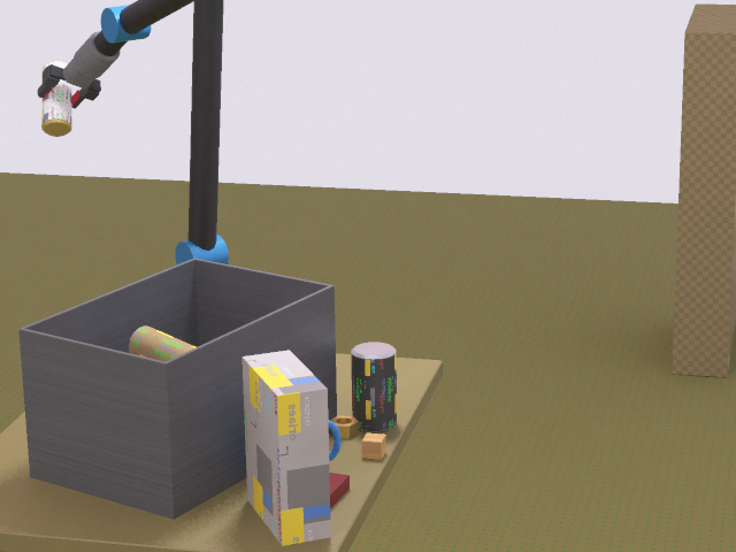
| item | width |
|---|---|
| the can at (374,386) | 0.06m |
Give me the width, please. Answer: 0.06m wide.
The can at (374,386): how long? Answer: 0.12m.
